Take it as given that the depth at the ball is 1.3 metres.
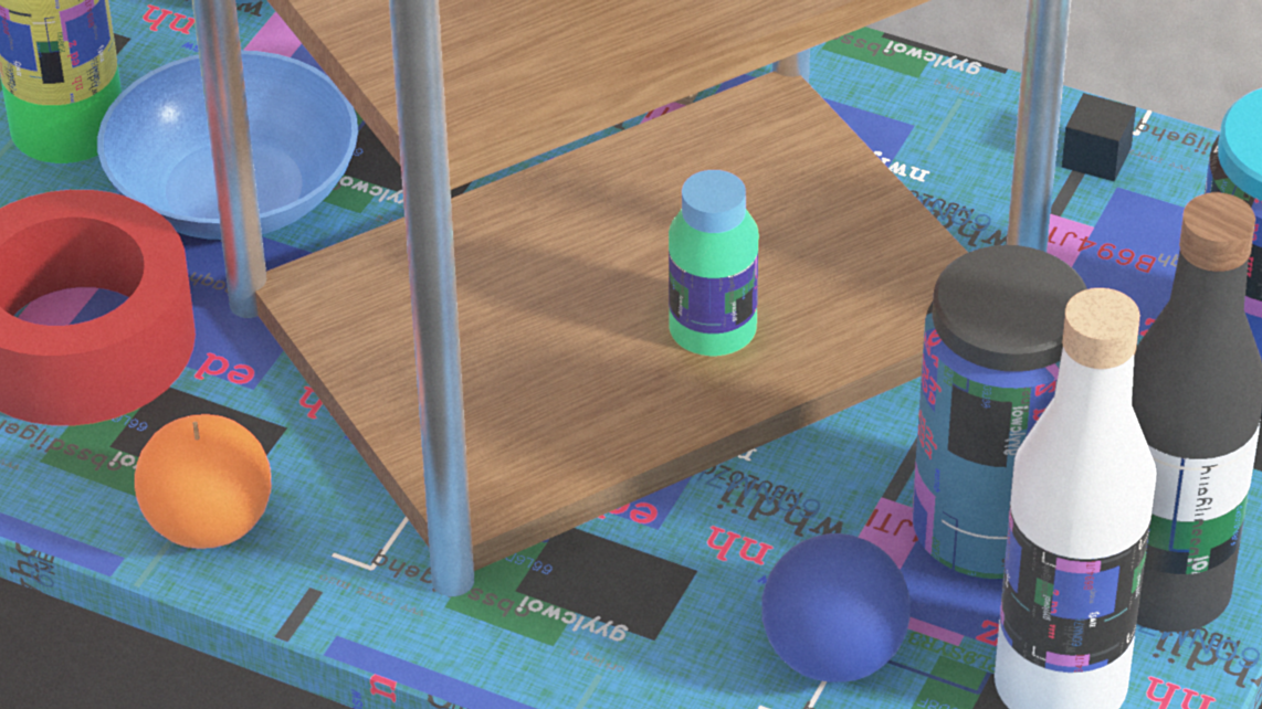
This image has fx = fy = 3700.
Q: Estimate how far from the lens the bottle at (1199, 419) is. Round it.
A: 1.3 metres
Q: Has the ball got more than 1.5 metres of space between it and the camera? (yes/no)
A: No
